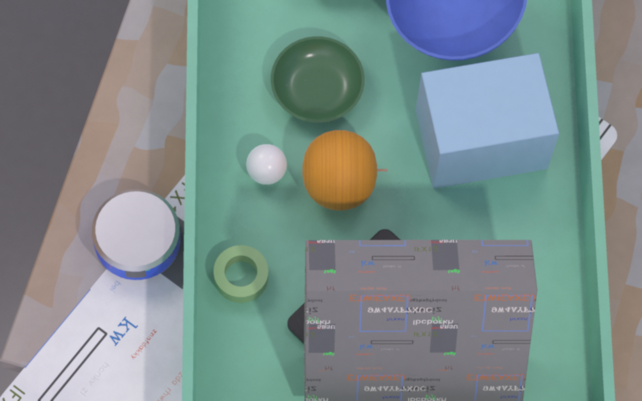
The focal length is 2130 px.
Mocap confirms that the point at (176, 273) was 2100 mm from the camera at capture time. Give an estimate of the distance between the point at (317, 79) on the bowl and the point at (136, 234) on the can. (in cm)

25 cm.

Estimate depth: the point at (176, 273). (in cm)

210 cm.

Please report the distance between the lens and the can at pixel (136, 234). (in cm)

208 cm.

